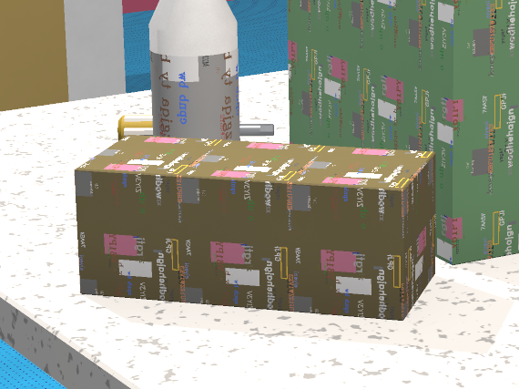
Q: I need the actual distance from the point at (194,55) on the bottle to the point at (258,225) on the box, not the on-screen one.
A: My estimate is 21.9 centimetres.
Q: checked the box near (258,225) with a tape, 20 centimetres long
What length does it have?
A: Based on your figure, 20 centimetres.
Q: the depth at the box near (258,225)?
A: 98 centimetres from the camera.
